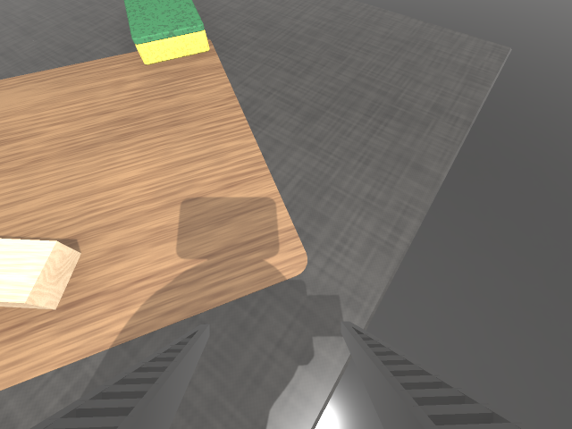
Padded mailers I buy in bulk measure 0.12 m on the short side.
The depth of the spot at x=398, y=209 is 0.2 m.
